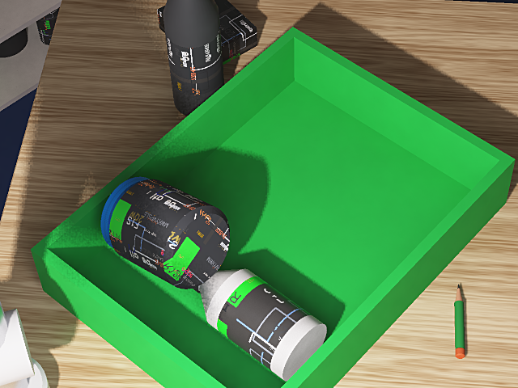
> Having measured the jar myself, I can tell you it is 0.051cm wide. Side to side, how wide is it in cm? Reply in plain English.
It looks closer to 8.3cm, so I'd double-check that 0.051cm.
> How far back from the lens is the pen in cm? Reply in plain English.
I'd say 123.7cm.
